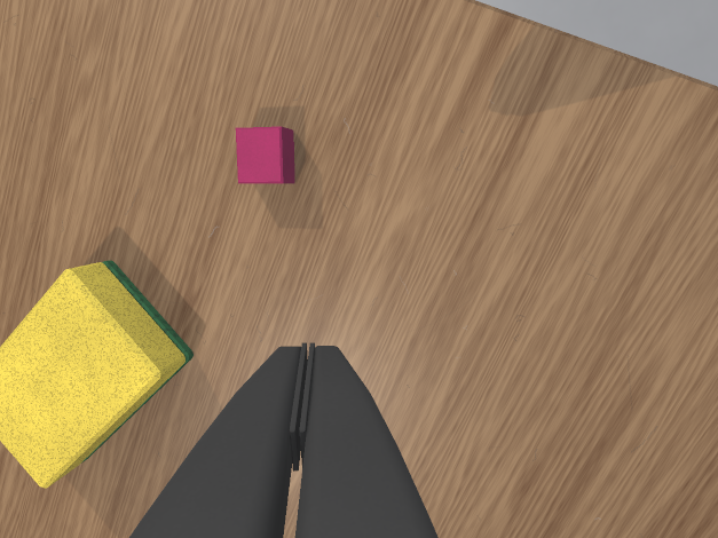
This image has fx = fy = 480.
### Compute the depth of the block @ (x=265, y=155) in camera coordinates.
Around 0.204 meters

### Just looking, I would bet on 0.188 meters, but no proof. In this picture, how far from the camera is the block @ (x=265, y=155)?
Around 0.204 meters

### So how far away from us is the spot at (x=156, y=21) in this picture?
Around 0.222 meters

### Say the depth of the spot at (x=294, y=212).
Around 0.222 meters

